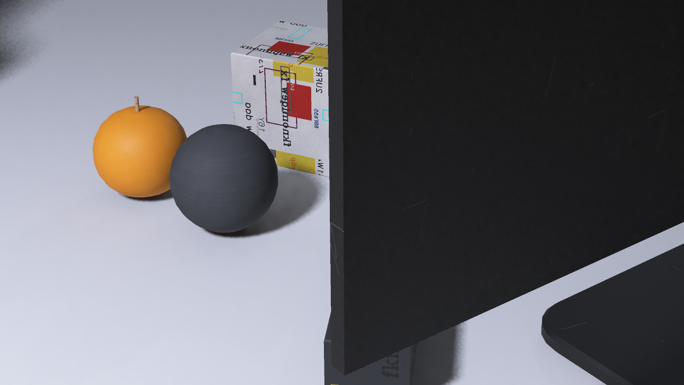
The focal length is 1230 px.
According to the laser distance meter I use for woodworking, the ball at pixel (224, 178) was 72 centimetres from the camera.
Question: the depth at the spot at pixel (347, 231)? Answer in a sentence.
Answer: The camera is 42.6 centimetres from the spot at pixel (347, 231).

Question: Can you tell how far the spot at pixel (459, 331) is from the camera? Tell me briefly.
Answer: 66.6 centimetres from the camera.

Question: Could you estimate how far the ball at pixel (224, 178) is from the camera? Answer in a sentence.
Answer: The stated value is 72 centimetres.

